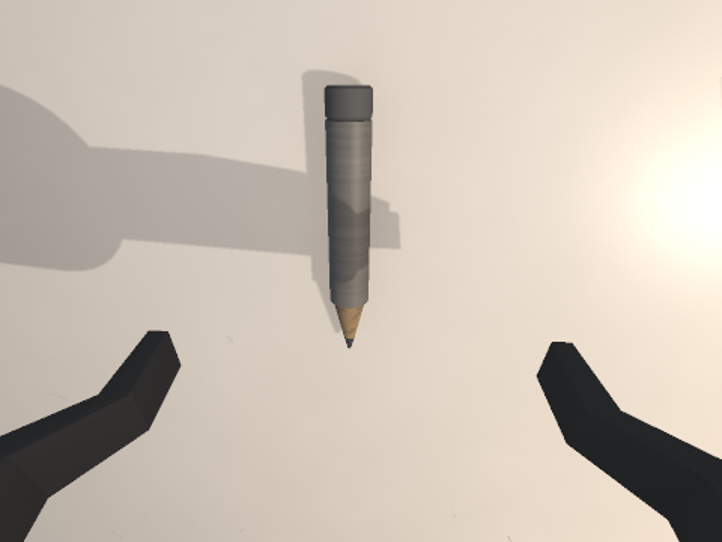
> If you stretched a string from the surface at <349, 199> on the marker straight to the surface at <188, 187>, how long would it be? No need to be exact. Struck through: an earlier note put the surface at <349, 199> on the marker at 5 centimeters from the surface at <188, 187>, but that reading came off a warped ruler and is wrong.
My estimate is 7 centimeters.
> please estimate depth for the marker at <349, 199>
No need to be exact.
13 centimeters, roughly.
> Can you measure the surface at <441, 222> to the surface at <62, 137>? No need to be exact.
The distance is about 15 centimeters.
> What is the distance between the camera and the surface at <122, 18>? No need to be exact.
Looks like 13 centimeters.
